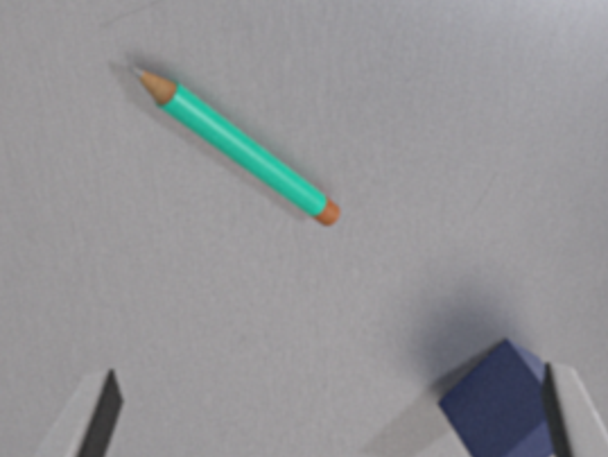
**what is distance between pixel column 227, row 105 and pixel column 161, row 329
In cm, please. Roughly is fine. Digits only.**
13

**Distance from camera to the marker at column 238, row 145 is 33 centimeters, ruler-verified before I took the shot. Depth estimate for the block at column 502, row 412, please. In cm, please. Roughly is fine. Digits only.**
51

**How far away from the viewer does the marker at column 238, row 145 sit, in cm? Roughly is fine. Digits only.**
33

